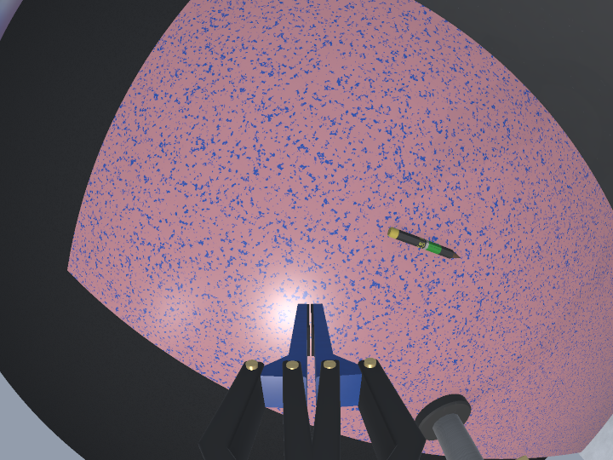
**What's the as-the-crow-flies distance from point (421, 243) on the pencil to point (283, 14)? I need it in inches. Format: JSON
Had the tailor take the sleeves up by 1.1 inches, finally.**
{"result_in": 11.8}

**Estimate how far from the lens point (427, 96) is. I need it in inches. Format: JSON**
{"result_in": 9.6}

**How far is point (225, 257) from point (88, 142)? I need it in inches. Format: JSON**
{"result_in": 63}

